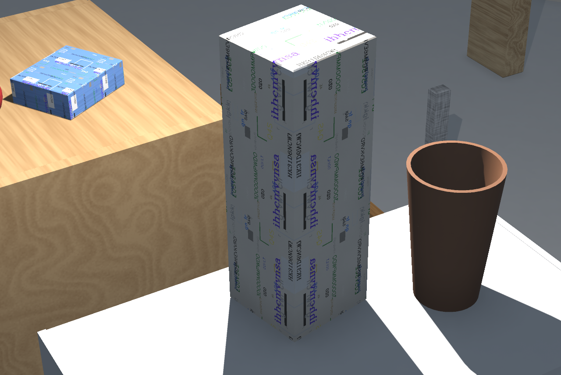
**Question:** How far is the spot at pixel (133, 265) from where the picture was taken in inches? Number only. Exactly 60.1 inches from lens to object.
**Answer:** 60.1

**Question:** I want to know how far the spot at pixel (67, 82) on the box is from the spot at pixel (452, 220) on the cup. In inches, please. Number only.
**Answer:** 27.6

